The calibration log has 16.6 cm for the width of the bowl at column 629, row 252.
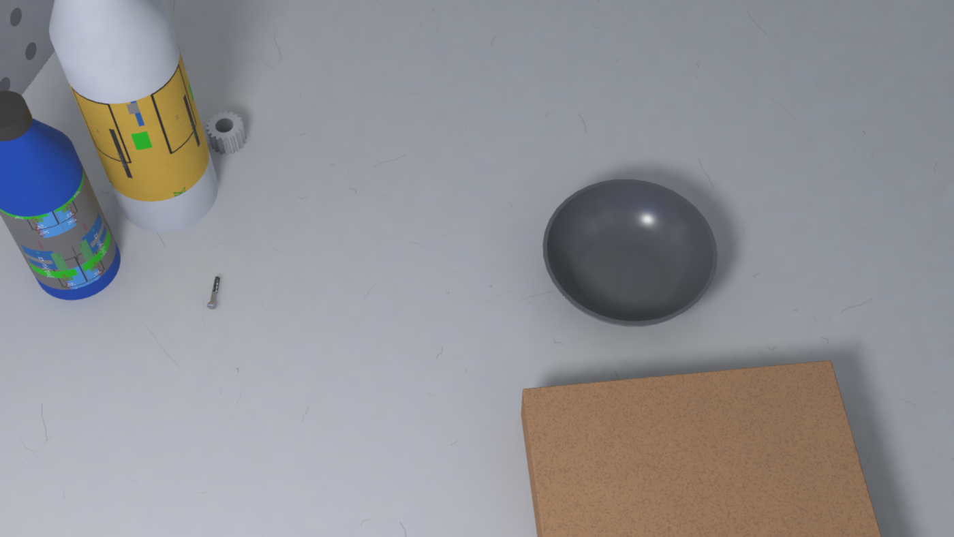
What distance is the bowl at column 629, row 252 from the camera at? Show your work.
Physical size ≈ 16.6 cm (as stated)
Opposite edges: (543, 252), (717, 252)
Size in the image = 717 - 543 = 174 px
Focal length ≈ 1270 px
Distance from the camera = focal length · physical size / size in the image = 1270 · 16.6 / 174 = 121.2 cm
